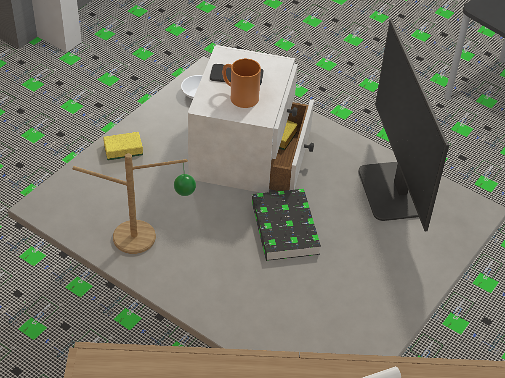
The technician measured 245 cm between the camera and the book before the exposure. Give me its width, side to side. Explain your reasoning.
Depth ≈ 245.0 cm (as stated)
Endpoints: (259, 230), (312, 218)
Apparent span = √((312 − 259)² + (230 − 218)²) = 54 px
Focal length ≈ 980 px
True span = depth × apparent span / focal length = 245.0 × 54 / 980 = 13.5 cm
